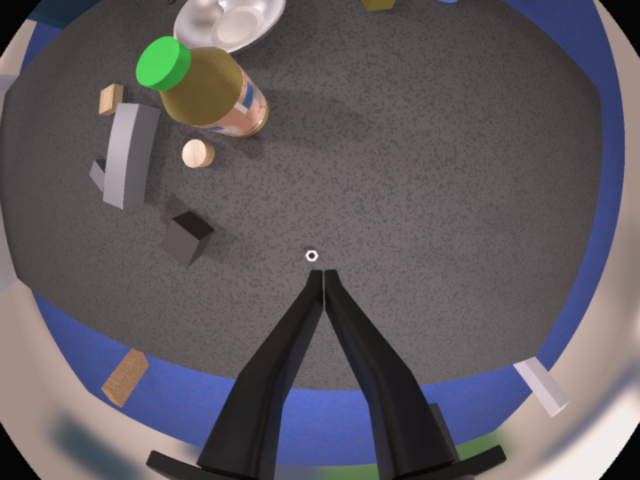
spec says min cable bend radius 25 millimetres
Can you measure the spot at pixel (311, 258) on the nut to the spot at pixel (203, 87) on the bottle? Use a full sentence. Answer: Measured point to point, the spot at pixel (311, 258) on the nut and the spot at pixel (203, 87) on the bottle are 211 millimetres apart.
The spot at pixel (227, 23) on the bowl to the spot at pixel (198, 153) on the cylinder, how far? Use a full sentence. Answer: A straight line from the spot at pixel (227, 23) on the bowl to the spot at pixel (198, 153) on the cylinder would be 177 millimetres long.
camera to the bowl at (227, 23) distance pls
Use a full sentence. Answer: The distance from the camera to the bowl at (227, 23) is 174 millimetres.
